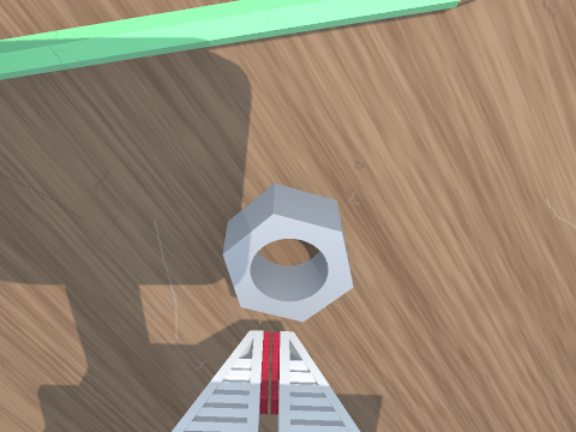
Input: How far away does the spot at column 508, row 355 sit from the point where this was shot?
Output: 15.6 cm.
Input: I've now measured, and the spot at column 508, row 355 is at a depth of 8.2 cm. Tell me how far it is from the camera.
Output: 8.2 cm.
